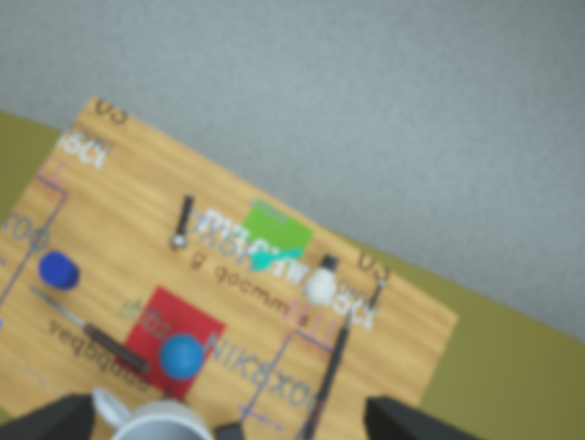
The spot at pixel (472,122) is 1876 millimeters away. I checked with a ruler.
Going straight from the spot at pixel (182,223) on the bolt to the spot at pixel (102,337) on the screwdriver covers 170 millimeters.
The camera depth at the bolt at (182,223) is 580 millimeters.
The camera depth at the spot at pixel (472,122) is 1876 millimeters.
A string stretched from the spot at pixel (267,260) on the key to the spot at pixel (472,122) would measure 1554 millimeters.
